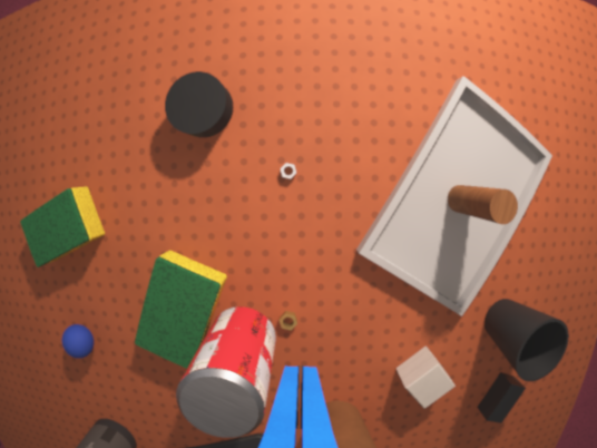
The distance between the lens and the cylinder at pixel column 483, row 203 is 23 cm.
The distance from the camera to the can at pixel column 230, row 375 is 21 cm.
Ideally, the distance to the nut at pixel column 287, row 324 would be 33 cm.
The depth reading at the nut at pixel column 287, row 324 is 32 cm.
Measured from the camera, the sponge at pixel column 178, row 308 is 29 cm away.
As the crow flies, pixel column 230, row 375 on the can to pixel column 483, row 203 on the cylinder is 22 cm.
